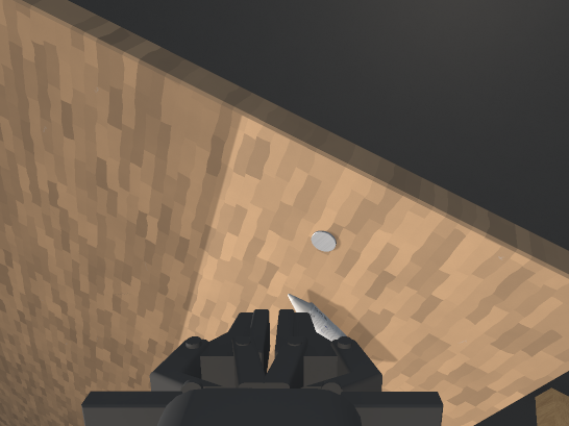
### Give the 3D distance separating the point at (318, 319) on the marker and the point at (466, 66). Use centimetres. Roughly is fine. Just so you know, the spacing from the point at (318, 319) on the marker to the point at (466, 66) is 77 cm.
77

